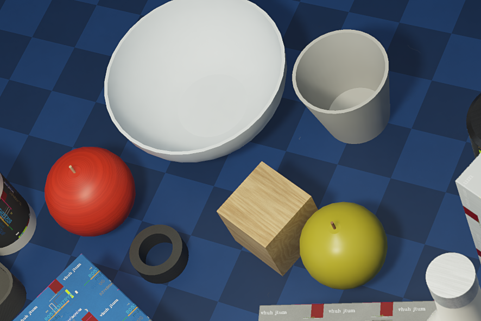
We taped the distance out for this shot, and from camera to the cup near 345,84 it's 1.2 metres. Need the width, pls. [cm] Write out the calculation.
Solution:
Depth: about 120.0 cm (from the question)
Edge pixels: (294, 88), (389, 85)
Size in the image = sqrt((389 - 294)^2 + (88 - 85)^2) = 95 px
Focal length: about 1400 px
True size = depth * size in the image / focal length = 120.0 * 95 / 1400 = 8.1 cm
